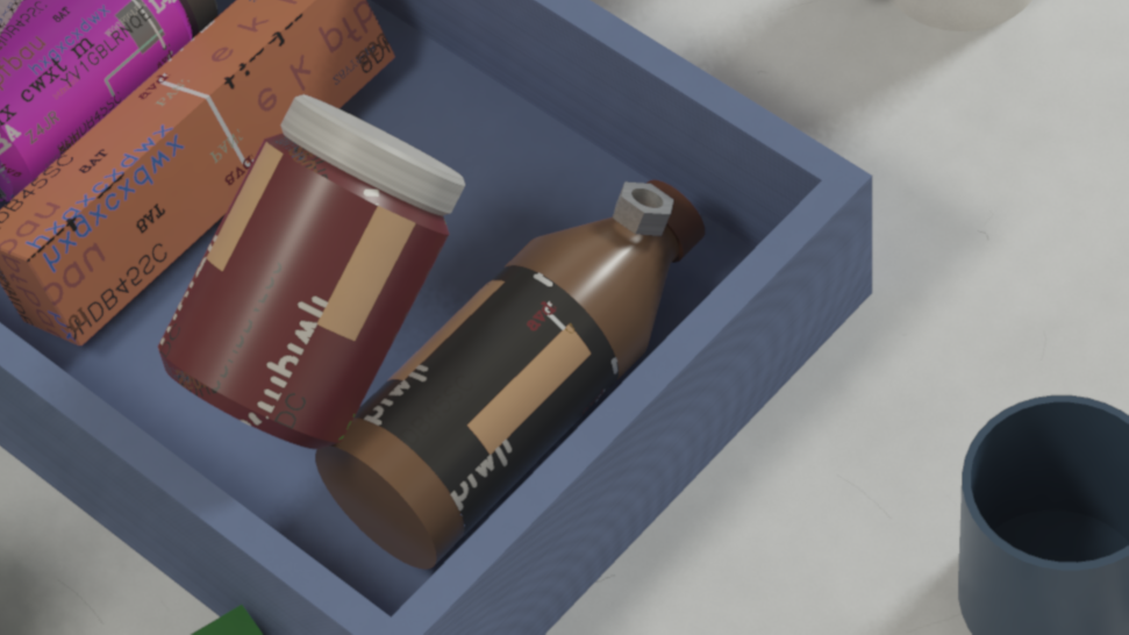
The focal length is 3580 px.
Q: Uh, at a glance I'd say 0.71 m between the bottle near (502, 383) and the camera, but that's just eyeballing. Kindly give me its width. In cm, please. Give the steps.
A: Distance ≈ 130.8 cm
Endpoints: (465, 305), (578, 418)
Apparent size = √((578 - 465)² + (418 - 305)²) = 160 px
True size = distance × apparent size / focal length = 130.8 × 160 / 3580 = 5.8 cm
